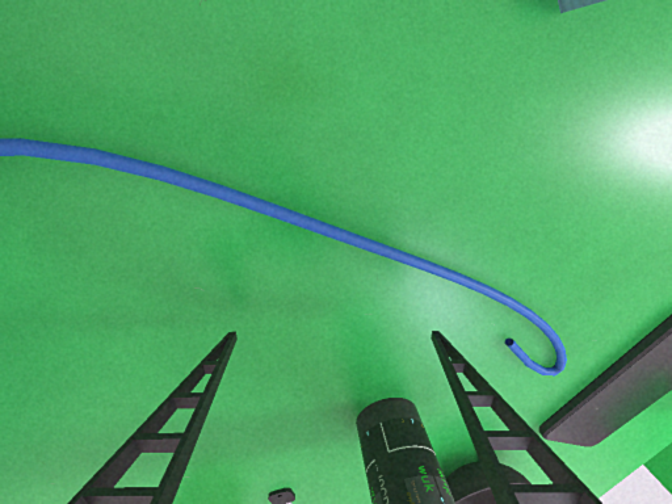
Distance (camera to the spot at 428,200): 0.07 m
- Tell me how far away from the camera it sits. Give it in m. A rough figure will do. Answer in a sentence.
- Seen from the camera, the spot at 428,200 lies at a depth of 0.07 m.
